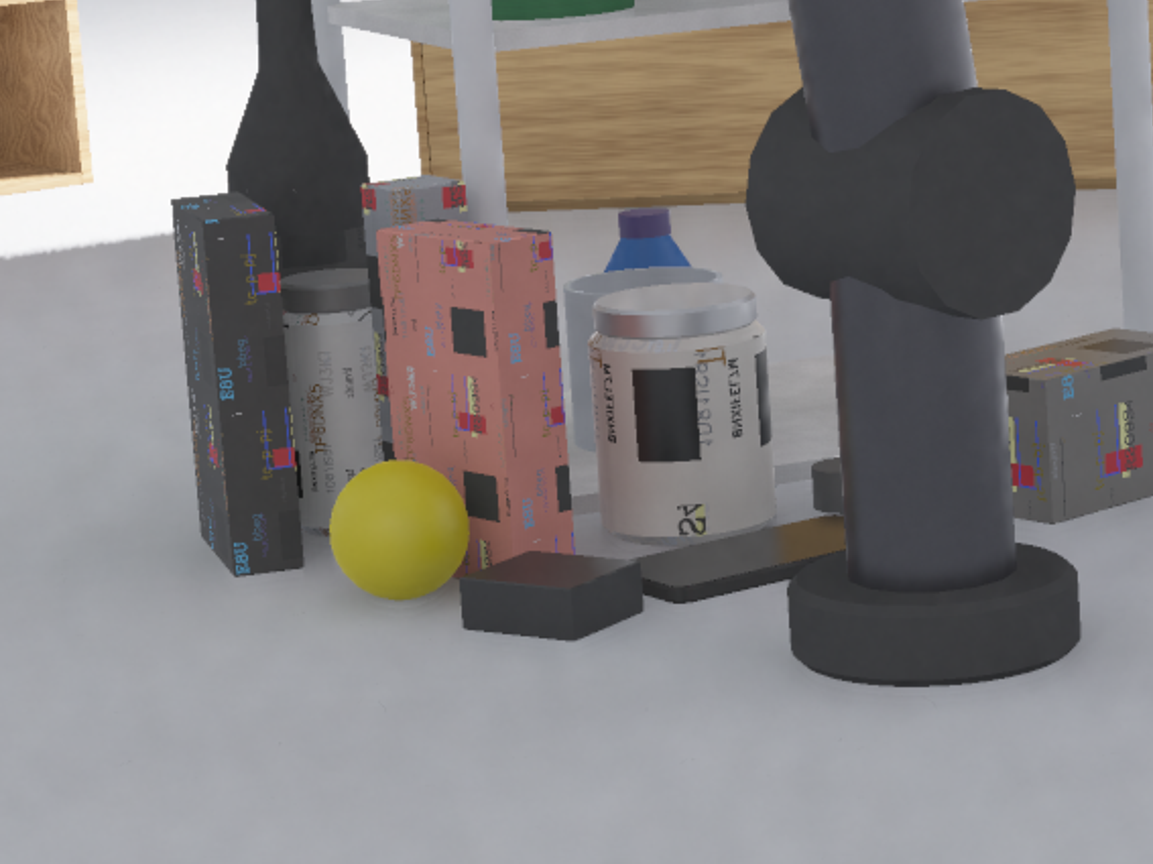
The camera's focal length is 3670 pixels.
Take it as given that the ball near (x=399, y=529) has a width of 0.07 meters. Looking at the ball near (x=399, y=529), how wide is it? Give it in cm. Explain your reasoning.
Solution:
Real size ~ 7.0 cm, as given
There's nothing to calculate: the width is 7.0 cm.
